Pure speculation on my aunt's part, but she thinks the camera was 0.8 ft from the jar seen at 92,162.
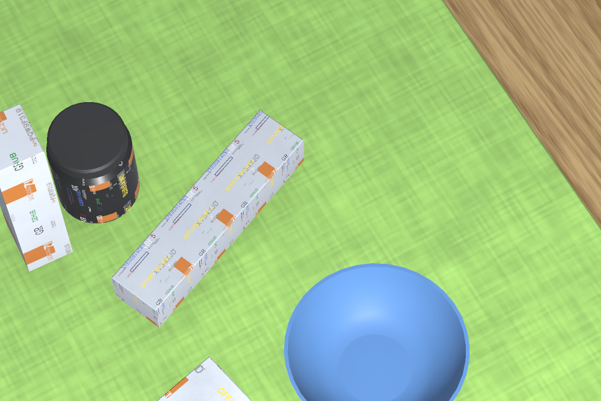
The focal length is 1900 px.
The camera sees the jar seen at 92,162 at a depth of 5 ft.
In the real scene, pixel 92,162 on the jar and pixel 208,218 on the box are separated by 0.4 ft, point to point.
